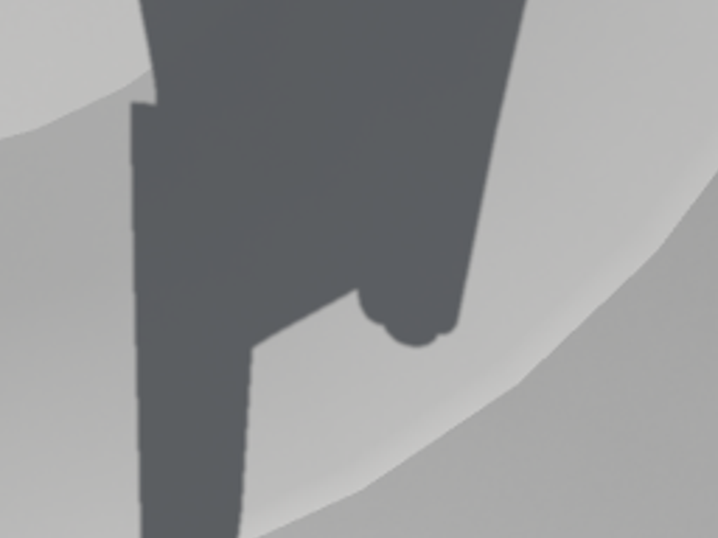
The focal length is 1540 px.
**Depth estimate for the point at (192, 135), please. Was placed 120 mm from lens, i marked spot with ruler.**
120 mm.

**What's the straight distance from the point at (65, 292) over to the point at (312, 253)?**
Approximately 19 mm.

